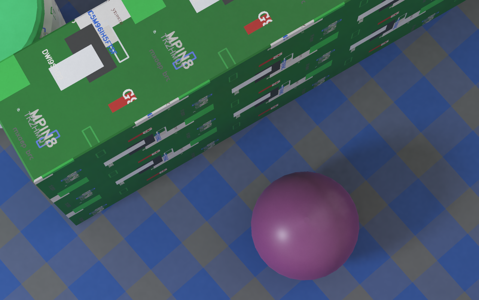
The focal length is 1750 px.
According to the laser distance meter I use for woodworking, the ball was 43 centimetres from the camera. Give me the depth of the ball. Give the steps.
Depth ≈ 43.0 cm (from the question)
So the depth is 43.0 cm.
